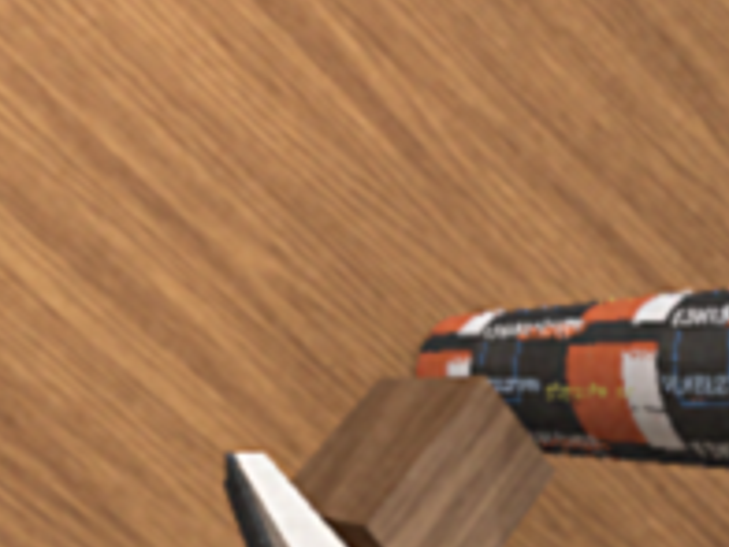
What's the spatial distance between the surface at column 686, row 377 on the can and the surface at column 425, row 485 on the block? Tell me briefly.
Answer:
Estimated: 7.9 centimeters.
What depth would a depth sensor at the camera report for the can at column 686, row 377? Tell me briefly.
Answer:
Depth: 29 centimeters.
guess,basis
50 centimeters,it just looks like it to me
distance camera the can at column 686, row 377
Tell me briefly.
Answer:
About 29 centimeters.
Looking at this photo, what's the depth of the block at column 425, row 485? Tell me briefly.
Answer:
That's 30.3 centimeters.
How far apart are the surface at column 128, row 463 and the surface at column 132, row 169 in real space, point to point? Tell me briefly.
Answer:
approx 10.5 centimeters
